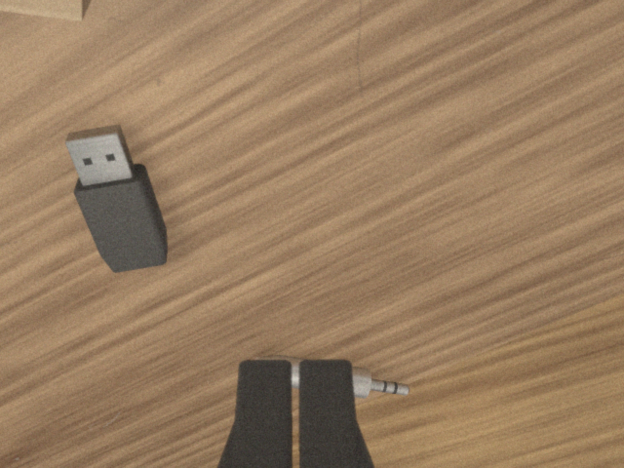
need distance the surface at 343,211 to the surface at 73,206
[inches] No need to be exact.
approx 3 inches

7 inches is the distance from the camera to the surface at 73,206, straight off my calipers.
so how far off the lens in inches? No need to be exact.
The camera is 7 inches from the surface at 73,206.

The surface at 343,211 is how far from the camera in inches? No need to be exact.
7 inches.

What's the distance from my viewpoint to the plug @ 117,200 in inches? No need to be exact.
It's 7 inches away.

